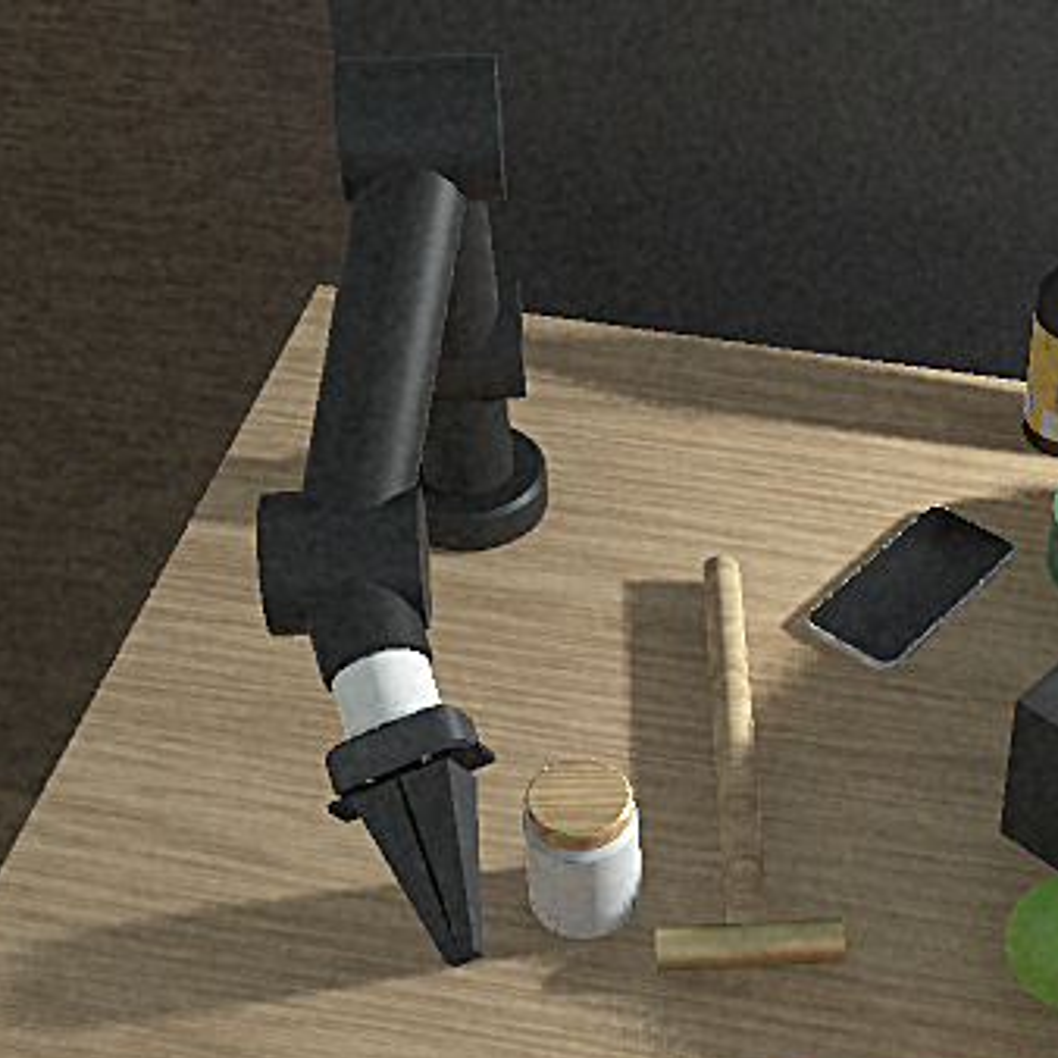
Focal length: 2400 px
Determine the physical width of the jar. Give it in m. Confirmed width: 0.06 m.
0.06
